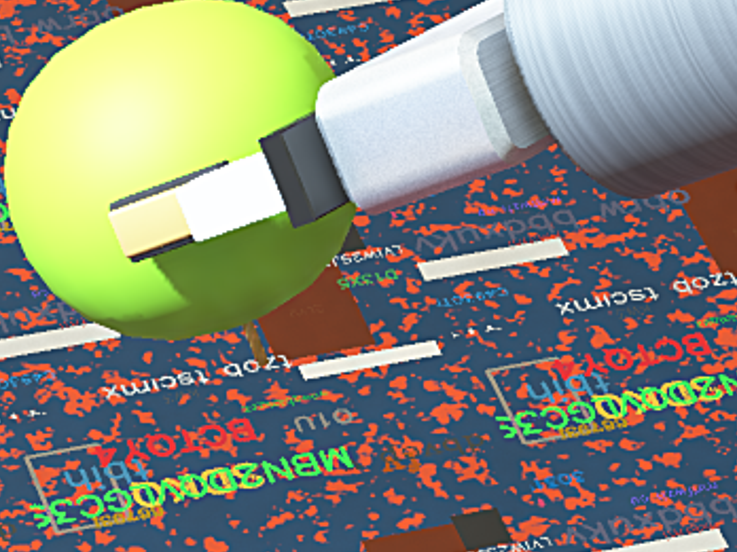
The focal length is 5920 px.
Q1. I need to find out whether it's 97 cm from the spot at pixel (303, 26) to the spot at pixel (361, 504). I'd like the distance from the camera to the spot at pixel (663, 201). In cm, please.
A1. Roughly 293 cm

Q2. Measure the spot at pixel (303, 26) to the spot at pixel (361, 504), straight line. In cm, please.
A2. Roughly 38 cm

